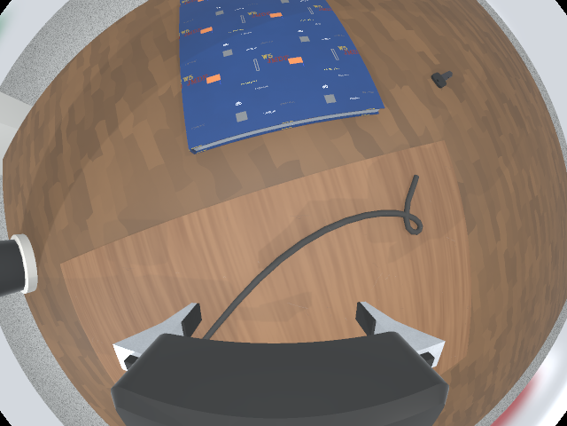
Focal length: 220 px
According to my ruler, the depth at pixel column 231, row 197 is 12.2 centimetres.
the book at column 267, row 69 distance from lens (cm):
11.4
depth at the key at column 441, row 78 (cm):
12.5
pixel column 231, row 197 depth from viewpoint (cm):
12.2
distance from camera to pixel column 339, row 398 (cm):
2.2
